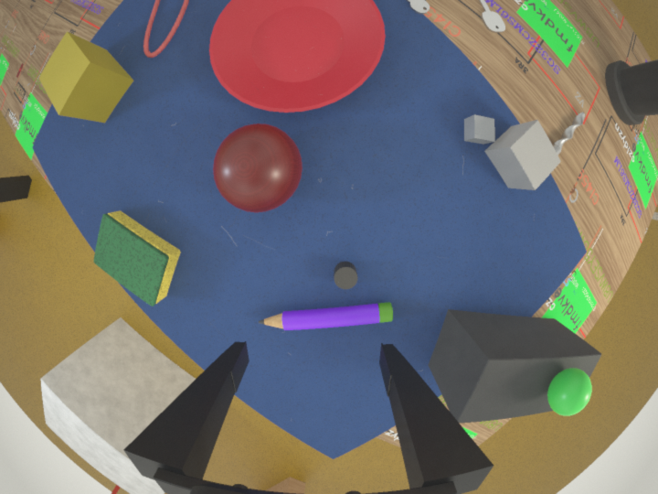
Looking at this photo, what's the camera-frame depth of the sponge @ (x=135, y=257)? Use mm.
223 millimeters
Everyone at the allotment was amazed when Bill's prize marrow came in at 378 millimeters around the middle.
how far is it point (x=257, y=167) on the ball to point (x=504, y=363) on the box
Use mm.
224 millimeters
